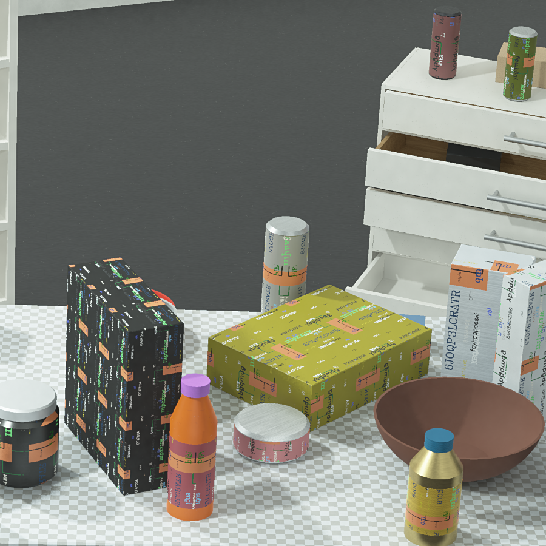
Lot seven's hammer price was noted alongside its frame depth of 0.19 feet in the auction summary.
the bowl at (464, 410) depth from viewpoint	9.4 feet
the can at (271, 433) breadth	0.3 feet
